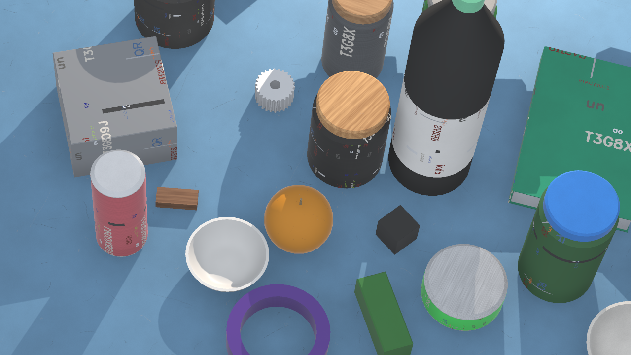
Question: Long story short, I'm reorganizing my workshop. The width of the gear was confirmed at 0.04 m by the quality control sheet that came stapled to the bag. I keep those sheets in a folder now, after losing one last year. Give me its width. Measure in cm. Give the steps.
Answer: Actual span ~ 4.0 cm (given)
So the width is 4.0 cm.
